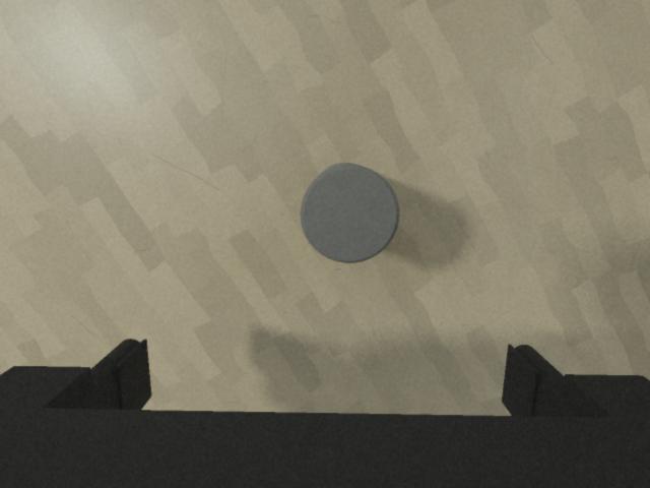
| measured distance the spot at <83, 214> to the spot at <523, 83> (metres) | 0.171 |
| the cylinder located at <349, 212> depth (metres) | 0.102 |
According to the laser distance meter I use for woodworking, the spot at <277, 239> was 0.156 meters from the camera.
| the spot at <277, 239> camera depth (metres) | 0.156 |
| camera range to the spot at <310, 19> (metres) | 0.139 |
